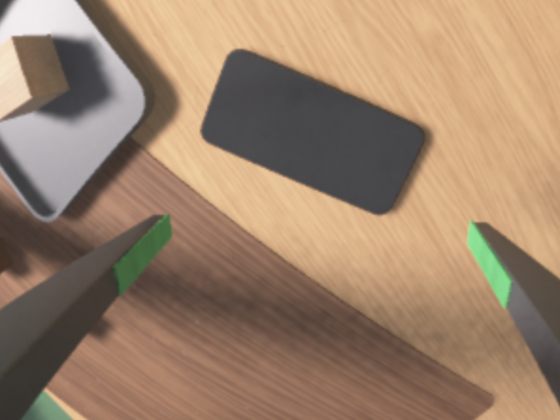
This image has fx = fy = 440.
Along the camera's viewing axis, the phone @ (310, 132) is 29.6 centimeters out.
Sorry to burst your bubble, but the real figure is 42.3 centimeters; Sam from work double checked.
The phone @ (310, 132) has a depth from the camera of 42.3 centimeters.
